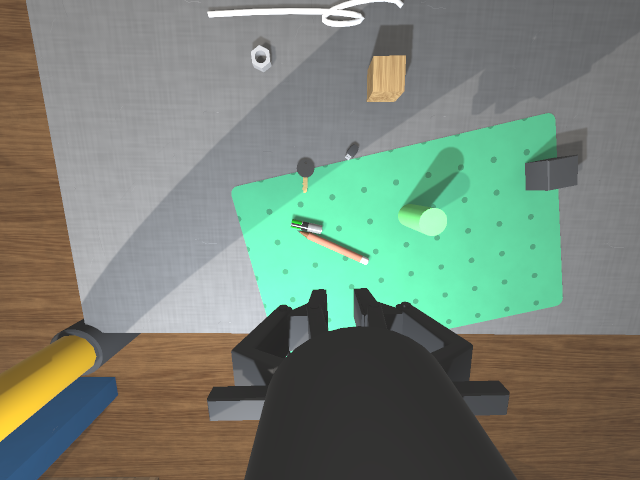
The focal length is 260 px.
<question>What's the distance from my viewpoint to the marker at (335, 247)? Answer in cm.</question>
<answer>Somewhere near 42 cm.</answer>
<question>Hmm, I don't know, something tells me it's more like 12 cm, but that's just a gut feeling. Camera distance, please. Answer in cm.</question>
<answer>42 cm or so.</answer>
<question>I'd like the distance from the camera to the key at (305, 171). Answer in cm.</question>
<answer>Close to 40.4 cm.</answer>
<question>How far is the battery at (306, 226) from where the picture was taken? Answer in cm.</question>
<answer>About 41.1 cm from the camera.</answer>
